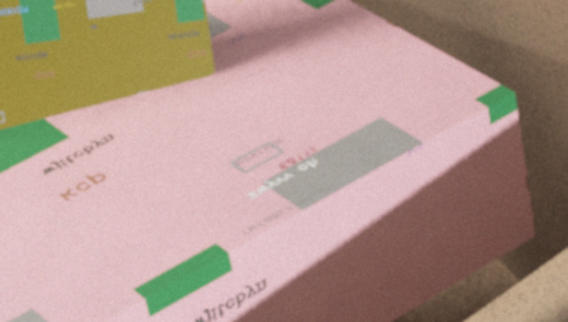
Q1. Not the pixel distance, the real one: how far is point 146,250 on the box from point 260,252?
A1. Around 36 millimetres.

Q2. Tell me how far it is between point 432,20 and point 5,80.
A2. Around 167 millimetres.

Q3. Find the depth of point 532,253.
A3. Around 942 millimetres.

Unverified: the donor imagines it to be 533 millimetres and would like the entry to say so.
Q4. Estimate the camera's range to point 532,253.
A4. Around 942 millimetres.

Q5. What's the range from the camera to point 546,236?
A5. Around 921 millimetres.

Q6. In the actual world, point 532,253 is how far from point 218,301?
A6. Around 220 millimetres.

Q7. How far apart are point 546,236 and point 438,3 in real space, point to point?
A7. Around 104 millimetres.

